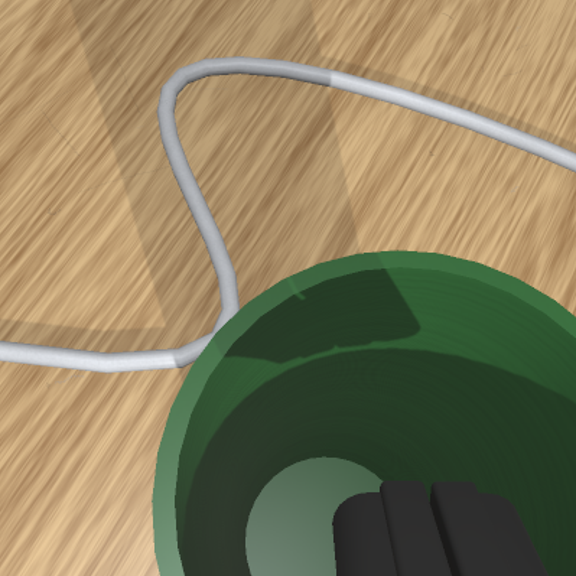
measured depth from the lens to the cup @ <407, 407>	15.7 centimetres.
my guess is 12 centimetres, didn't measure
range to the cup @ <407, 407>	15.7 centimetres.
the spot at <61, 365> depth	20.7 centimetres.
